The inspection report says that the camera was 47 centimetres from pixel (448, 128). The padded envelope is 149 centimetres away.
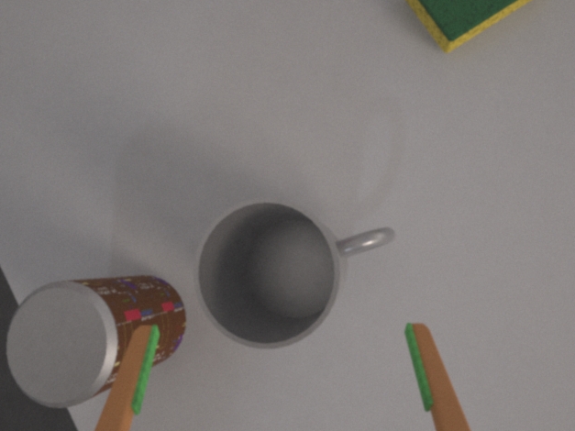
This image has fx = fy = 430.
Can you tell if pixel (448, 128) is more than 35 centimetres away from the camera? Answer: Yes.
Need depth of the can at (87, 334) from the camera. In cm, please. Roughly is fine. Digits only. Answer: 35
